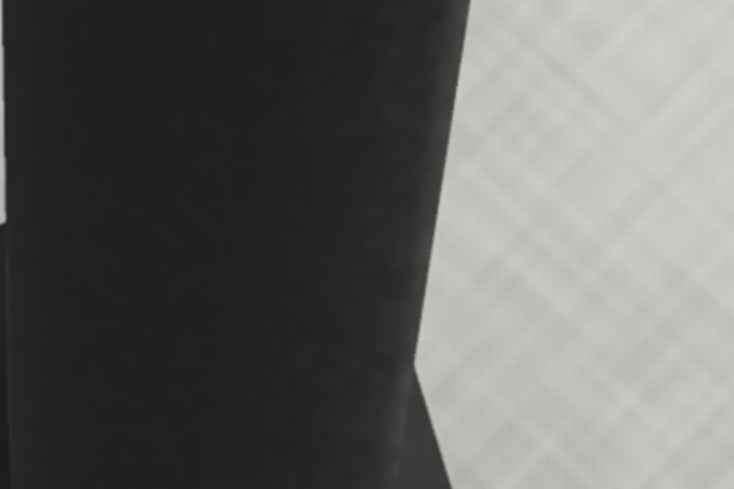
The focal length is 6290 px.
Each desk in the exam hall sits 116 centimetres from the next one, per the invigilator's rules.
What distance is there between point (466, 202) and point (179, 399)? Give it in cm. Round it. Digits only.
35
